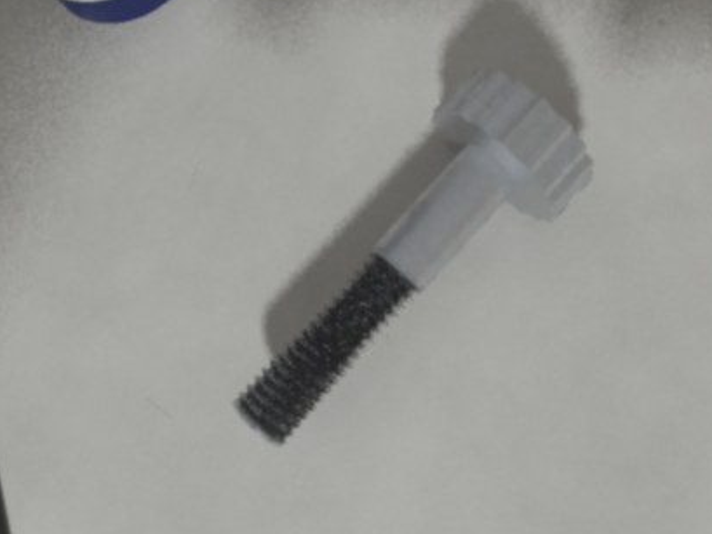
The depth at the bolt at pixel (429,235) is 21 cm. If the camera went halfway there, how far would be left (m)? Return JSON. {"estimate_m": 0.105}
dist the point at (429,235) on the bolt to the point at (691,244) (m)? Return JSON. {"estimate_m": 0.085}
